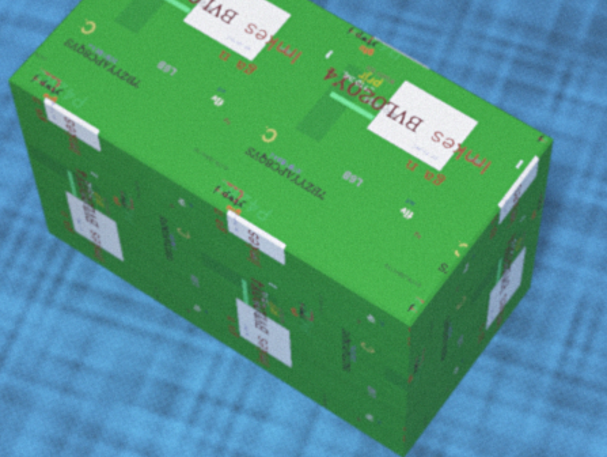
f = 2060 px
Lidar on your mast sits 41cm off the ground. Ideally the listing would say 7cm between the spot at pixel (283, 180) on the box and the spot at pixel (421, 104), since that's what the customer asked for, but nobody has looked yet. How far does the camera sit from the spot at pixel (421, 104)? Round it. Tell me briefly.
I'd say 50cm.
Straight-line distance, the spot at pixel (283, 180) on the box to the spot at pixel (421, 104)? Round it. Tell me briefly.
It's about 4cm.
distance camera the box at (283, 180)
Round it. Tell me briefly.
49cm.
